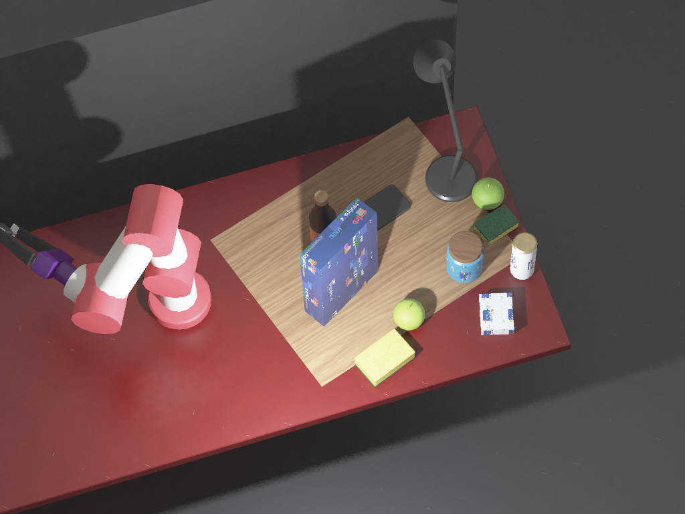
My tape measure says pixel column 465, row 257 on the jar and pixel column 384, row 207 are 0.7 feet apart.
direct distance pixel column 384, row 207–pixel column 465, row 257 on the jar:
0.7 feet
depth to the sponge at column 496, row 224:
12.4 feet
